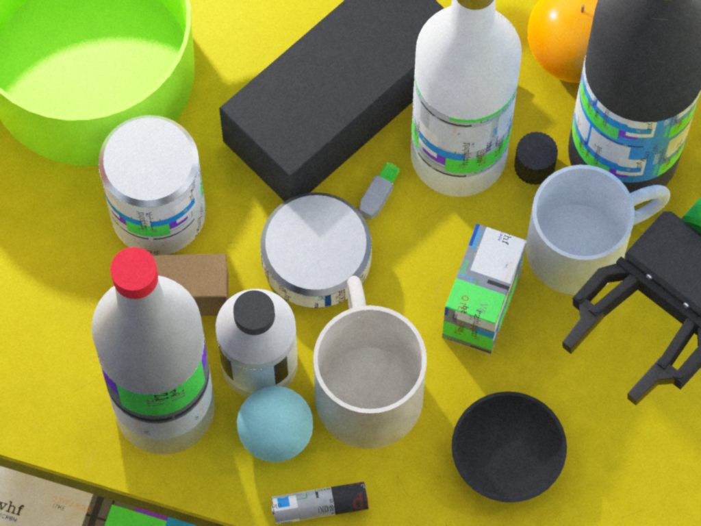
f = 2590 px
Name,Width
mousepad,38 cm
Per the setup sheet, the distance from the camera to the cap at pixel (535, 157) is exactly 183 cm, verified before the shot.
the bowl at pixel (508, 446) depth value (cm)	178
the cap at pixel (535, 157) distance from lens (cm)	183
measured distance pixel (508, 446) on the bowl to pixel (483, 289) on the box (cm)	11
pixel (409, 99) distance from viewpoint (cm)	186
